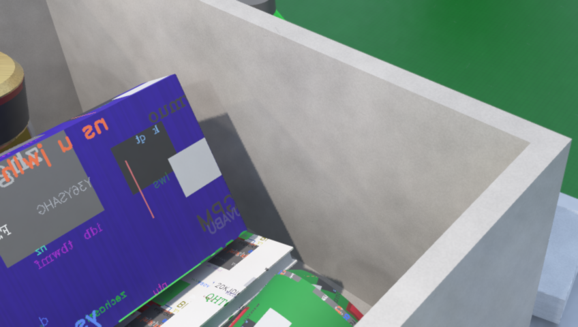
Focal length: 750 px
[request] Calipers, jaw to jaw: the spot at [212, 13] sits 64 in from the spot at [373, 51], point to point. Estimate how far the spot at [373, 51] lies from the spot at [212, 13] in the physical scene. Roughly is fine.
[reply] 64 in
